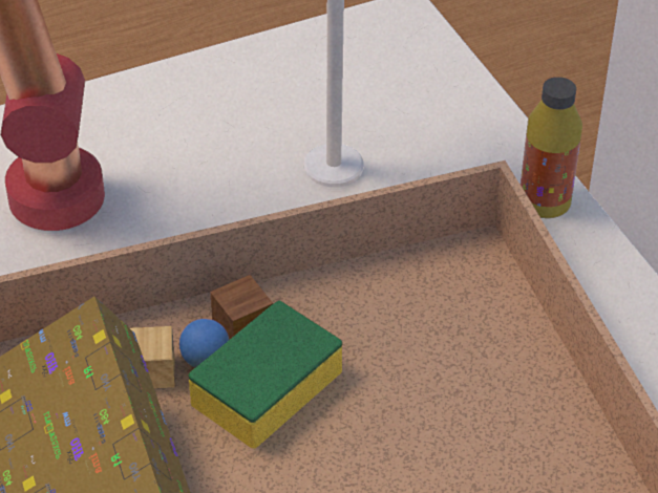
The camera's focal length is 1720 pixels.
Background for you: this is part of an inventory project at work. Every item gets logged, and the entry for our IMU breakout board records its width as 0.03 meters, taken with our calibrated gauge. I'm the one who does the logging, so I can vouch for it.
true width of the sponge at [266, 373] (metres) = 0.08
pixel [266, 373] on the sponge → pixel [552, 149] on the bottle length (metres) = 0.34
